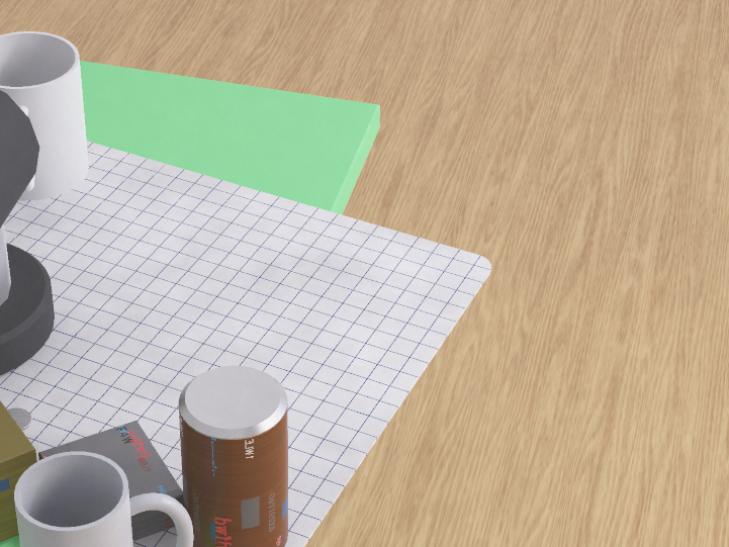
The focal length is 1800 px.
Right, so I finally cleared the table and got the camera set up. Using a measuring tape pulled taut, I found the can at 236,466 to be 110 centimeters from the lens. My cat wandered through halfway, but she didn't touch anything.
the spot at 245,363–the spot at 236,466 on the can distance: 23 centimeters
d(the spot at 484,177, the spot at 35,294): 171 centimeters
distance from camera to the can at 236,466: 110 centimeters
